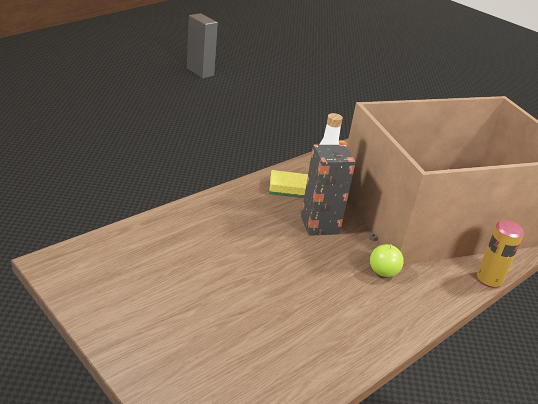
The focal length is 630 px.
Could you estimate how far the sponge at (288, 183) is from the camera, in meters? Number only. 1.44
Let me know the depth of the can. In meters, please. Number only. 1.21
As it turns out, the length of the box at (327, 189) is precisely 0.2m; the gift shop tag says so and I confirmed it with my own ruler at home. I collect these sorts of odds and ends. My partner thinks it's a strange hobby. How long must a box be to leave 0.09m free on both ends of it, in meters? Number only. 0.38
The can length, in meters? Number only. 0.14
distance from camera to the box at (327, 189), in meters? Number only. 1.3
